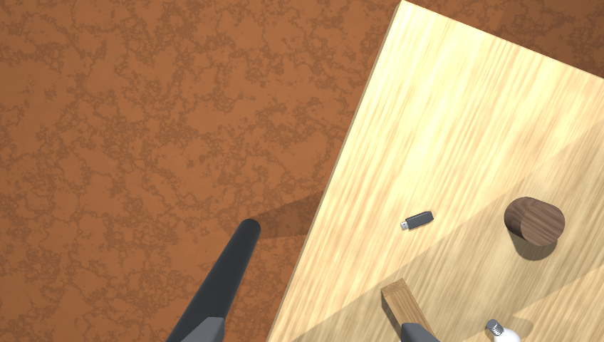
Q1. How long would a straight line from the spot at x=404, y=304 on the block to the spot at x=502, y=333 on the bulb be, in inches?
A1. 4.9

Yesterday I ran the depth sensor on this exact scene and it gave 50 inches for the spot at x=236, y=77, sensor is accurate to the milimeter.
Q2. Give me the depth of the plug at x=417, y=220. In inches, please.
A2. 15.9

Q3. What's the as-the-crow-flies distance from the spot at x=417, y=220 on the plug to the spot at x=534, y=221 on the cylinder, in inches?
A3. 4.7

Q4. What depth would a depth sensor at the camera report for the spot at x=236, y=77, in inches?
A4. 50

